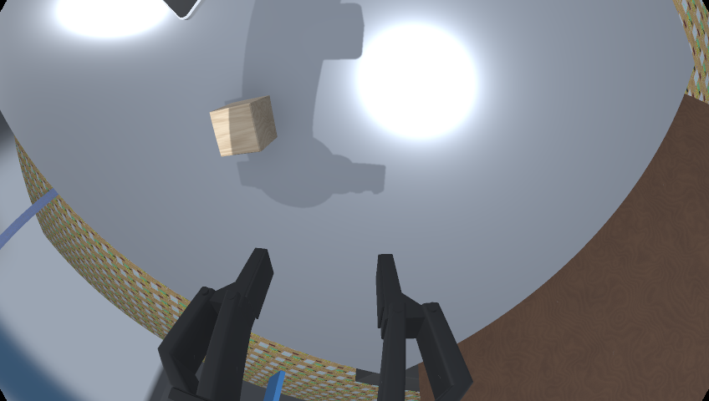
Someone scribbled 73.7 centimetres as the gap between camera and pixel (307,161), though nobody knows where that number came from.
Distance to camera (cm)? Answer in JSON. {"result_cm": 20.8}
